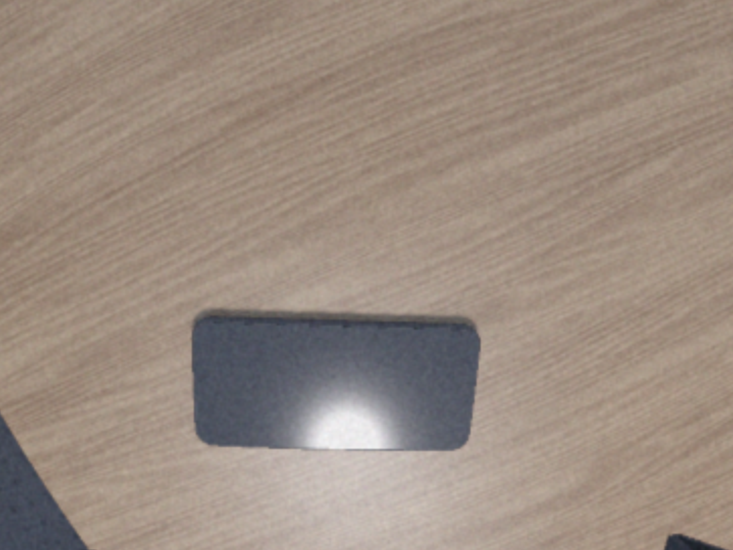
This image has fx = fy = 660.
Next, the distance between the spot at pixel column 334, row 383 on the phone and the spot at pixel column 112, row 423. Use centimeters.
13.4 centimetres.
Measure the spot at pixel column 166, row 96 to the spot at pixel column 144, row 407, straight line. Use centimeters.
17.4 centimetres.
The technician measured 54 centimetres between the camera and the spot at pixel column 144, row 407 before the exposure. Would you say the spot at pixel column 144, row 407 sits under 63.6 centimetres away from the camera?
Yes.
